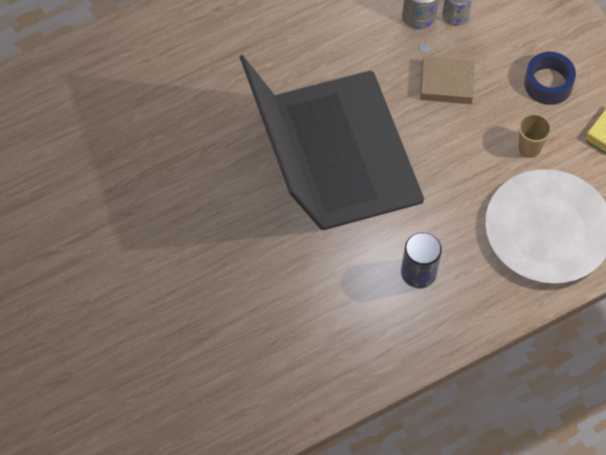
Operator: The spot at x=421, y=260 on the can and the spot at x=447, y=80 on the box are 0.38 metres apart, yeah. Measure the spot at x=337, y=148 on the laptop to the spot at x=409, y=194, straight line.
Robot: Around 0.14 metres
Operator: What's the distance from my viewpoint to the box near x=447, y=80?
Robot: Around 3.57 metres
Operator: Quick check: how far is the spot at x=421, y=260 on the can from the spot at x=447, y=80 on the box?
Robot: 0.38 metres
